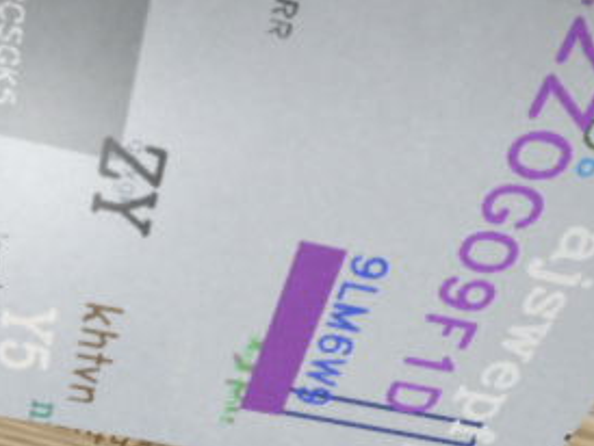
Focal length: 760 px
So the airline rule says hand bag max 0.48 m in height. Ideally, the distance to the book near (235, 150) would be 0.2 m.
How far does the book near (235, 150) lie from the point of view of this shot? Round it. 0.18 m.
